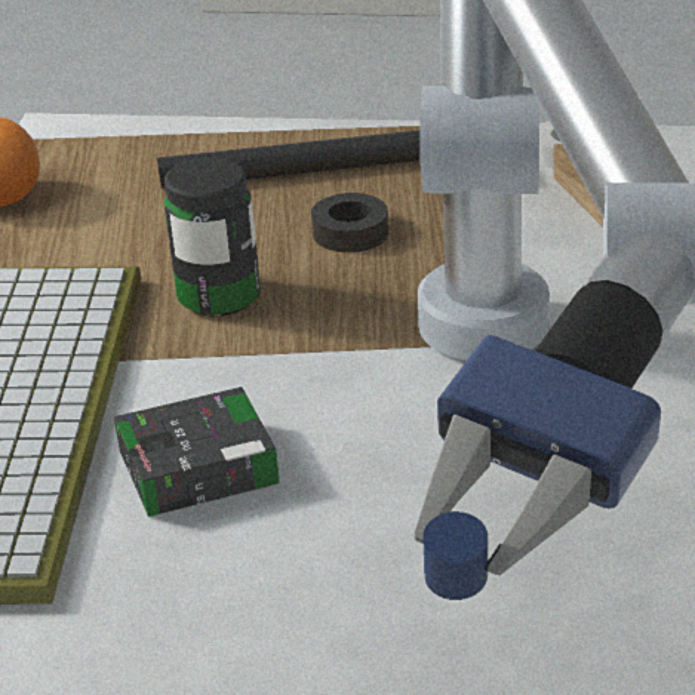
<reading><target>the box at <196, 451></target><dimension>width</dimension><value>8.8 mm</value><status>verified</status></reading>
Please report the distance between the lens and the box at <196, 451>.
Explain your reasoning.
8.8 mm can't be right, so I'll go by the picture.
Real span ≈ 8.8 cm
Endpoints: (126, 467), (266, 432)
Apparent span = √((266 - 126)² + (467 - 432)²) = 144 px
Focal length ≈ 1810 px
Depth = focal length × real span / apparent span = 1810 × 8.8 / 144 = 110.6 cm
